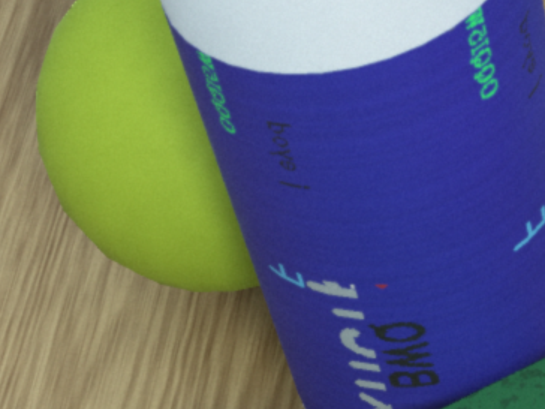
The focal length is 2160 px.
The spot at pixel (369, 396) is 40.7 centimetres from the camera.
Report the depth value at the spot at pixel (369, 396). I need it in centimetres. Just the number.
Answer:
40.7
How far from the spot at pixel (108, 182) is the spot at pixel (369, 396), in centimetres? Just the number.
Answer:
7.5
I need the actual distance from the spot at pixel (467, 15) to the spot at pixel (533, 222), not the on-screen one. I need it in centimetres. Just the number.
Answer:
5.3
